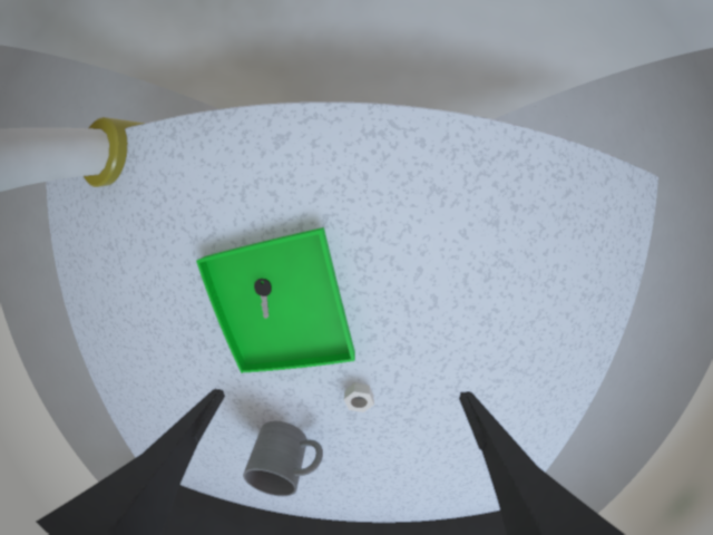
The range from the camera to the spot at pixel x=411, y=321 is 30.2 cm.
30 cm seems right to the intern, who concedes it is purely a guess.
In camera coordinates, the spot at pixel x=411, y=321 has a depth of 30.2 cm.
